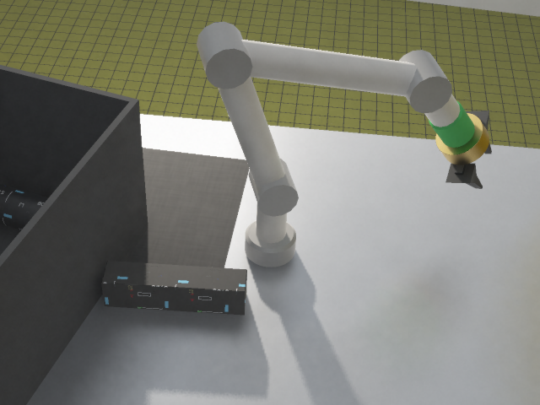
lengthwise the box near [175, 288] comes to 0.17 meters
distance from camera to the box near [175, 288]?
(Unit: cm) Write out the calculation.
Actual size: about 17.0 cm, as given
Opposite edges: (101, 283), (245, 292)
Size in pixels = sqrt((245 - 101)^2 + (292 - 283)^2) = 144 px
Focal length: about 910 px
Distance = focal length * actual size / size in pixels = 910 * 17.0 / 144 = 107.4 cm
